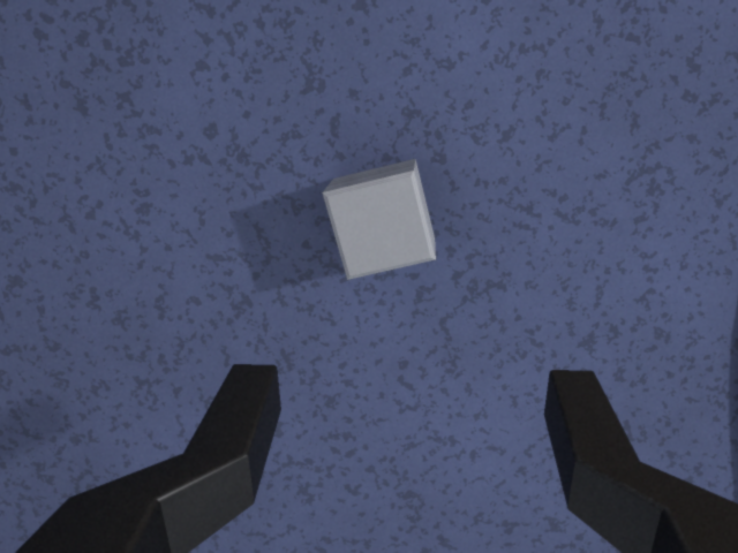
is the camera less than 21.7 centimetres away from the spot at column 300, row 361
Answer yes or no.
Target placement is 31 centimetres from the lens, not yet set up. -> no
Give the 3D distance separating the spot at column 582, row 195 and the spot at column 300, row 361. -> Close to 12.9 centimetres.
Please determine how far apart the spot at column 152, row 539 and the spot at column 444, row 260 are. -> Around 17.4 centimetres, point to point.
